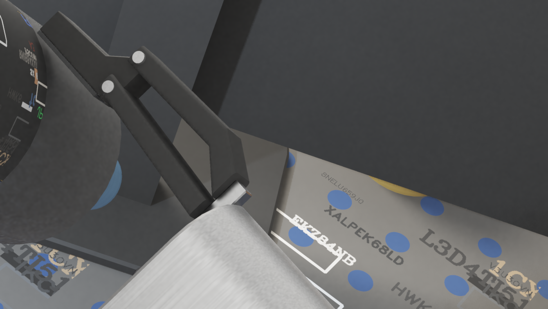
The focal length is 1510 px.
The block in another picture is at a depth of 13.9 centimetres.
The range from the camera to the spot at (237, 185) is 52 centimetres.
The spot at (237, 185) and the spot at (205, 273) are 3.9 centimetres apart.
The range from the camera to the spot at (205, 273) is 49.5 centimetres.
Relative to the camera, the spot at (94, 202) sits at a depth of 61.8 centimetres.
